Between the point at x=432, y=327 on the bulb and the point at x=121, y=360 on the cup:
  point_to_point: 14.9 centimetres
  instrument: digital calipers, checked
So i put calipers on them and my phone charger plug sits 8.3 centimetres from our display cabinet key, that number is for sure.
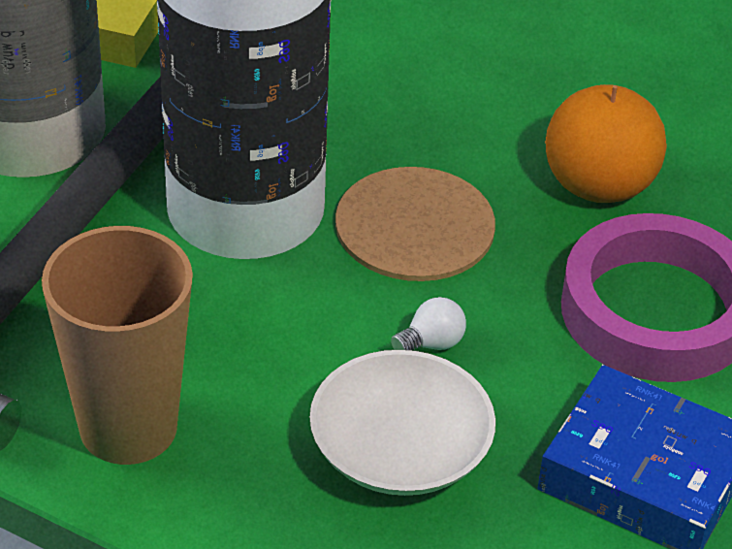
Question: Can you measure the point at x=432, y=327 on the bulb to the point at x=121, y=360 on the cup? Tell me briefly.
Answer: It comes to 14.9 centimetres.

